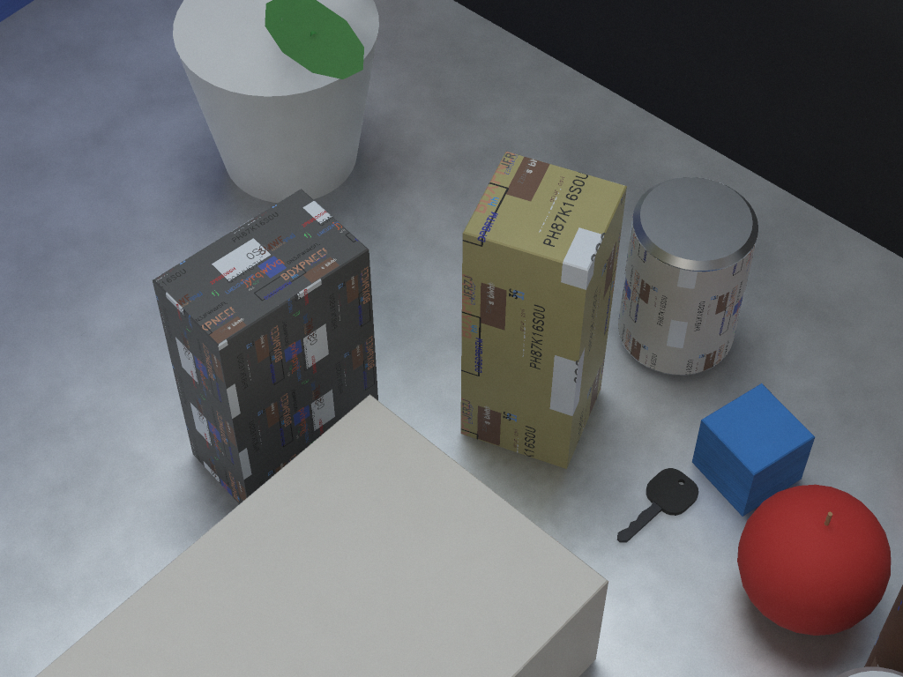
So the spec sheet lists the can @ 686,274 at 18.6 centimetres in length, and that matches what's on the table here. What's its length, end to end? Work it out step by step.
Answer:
True size ≈ 18.6 cm (given)
There's nothing to calculate: the length is 18.6 cm.
